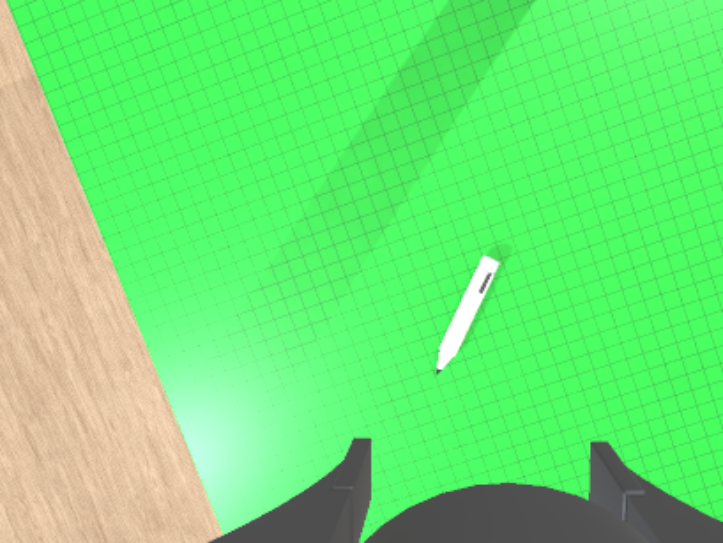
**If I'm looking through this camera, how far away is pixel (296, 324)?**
about 466 millimeters

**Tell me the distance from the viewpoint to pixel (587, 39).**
about 391 millimeters

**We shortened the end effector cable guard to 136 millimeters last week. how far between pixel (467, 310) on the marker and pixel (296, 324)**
about 145 millimeters

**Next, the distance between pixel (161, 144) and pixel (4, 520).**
about 1543 millimeters

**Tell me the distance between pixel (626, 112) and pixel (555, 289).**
about 150 millimeters

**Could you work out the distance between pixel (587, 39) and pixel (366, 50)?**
about 173 millimeters

